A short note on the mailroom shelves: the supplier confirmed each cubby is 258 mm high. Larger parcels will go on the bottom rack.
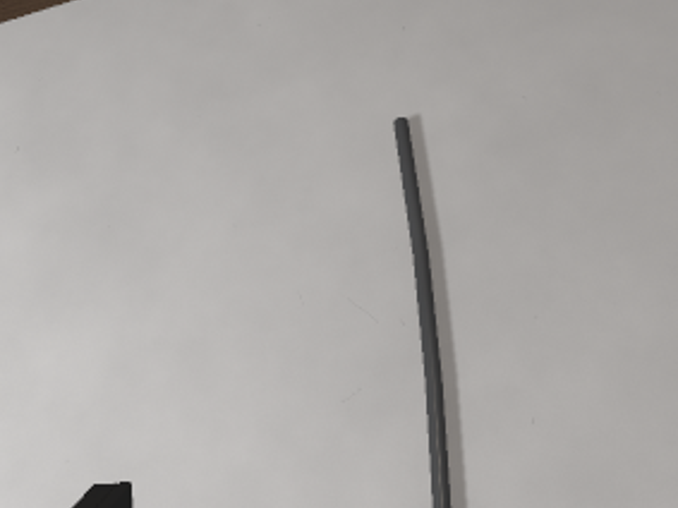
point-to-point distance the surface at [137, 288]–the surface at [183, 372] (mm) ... 45
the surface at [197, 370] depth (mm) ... 337
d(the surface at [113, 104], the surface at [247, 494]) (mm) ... 201
